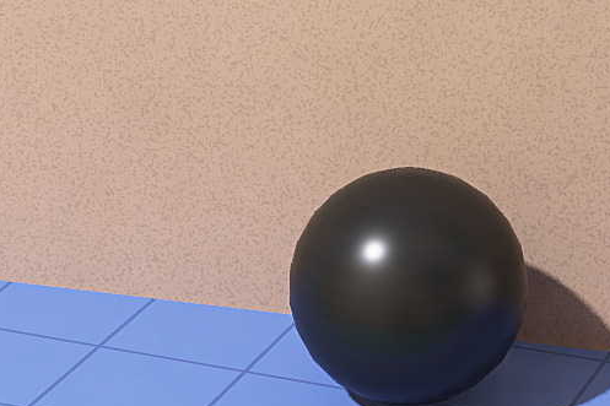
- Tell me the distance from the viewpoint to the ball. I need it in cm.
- approx. 64.1 centimetres
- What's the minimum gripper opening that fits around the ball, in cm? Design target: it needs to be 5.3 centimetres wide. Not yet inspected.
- approx. 5.5 centimetres
